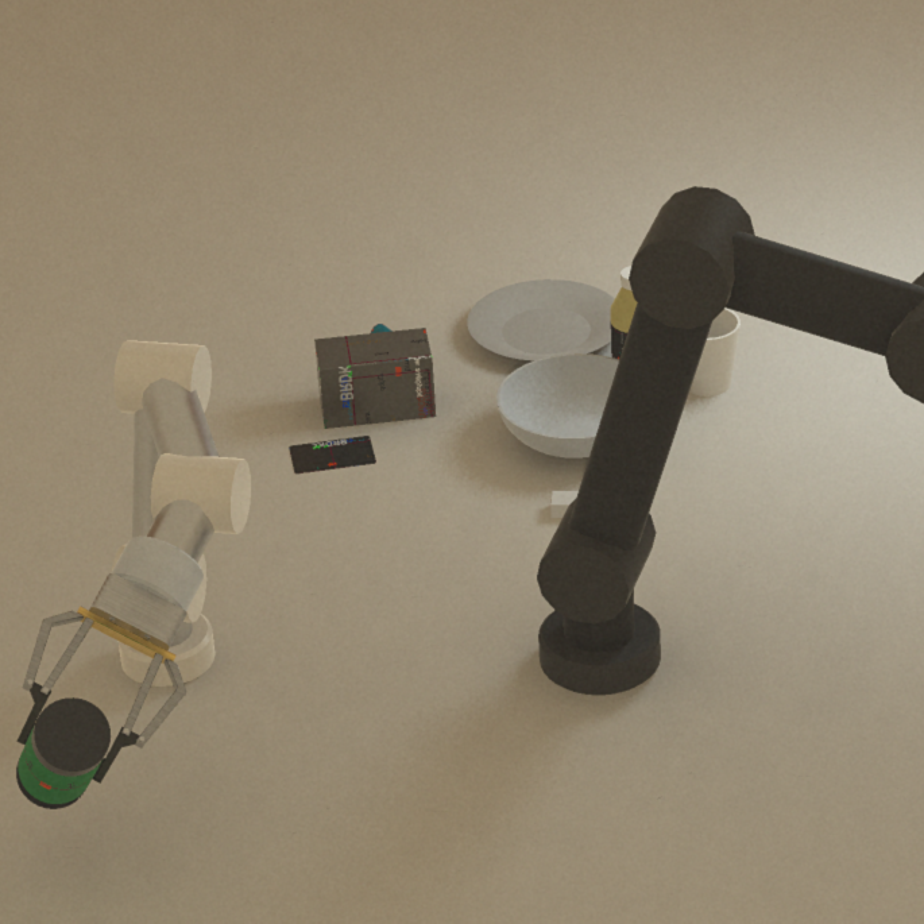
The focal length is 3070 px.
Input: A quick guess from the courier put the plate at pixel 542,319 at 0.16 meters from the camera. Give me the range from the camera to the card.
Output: ~3.22 meters
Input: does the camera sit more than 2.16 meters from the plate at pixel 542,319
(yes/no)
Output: Yes
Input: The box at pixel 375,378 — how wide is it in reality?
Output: ~0.12 meters
